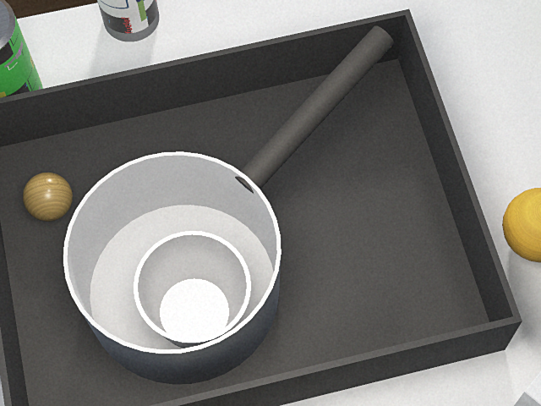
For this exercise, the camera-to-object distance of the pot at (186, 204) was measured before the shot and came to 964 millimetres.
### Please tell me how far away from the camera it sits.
964 millimetres

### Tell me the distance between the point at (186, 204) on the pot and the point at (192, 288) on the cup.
85 millimetres

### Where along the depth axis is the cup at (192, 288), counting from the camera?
917 millimetres

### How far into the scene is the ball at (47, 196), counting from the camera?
931 millimetres

